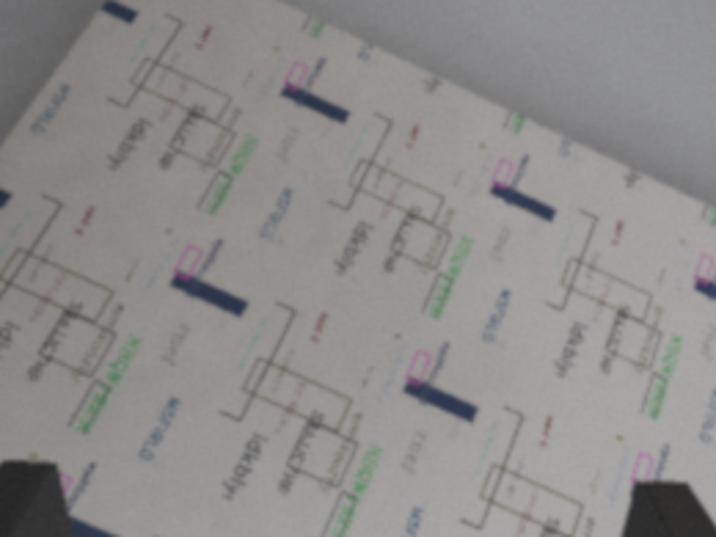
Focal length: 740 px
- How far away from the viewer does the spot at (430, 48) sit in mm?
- 224 mm
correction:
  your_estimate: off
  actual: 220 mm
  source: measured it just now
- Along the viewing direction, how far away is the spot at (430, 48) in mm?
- 220 mm
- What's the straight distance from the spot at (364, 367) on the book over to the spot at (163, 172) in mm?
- 62 mm
